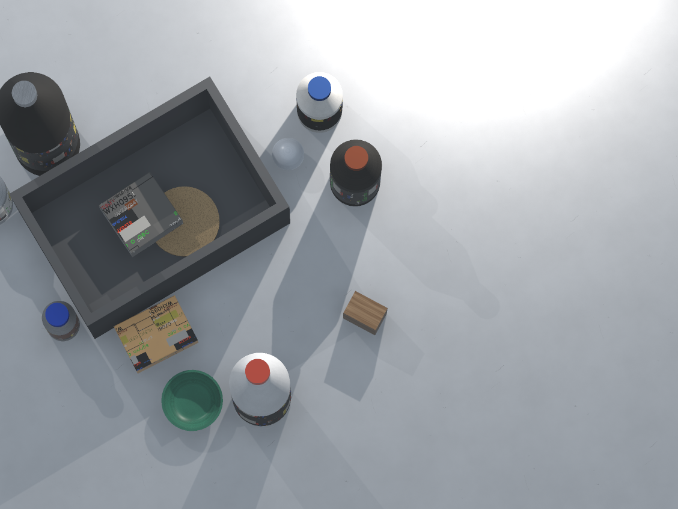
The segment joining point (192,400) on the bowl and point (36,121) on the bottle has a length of 0.45m.
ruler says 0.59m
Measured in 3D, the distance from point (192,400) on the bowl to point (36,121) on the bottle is 0.59m.
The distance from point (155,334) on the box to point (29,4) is 0.64m.
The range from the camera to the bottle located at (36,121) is 4.88m.
